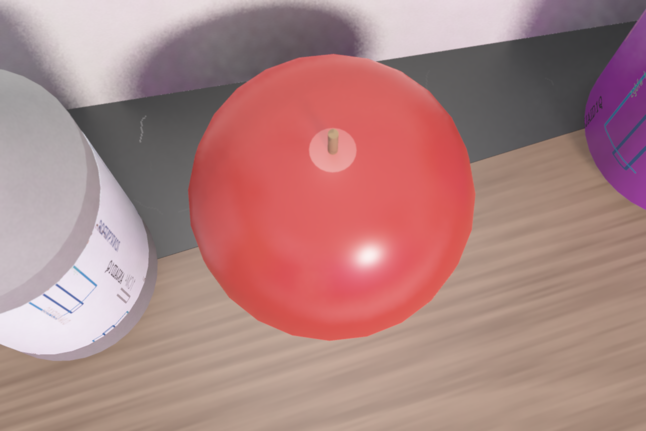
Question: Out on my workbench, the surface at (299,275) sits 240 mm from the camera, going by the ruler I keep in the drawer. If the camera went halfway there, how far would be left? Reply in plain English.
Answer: It works out to 120 mm.

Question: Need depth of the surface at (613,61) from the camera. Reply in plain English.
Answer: 297 mm.

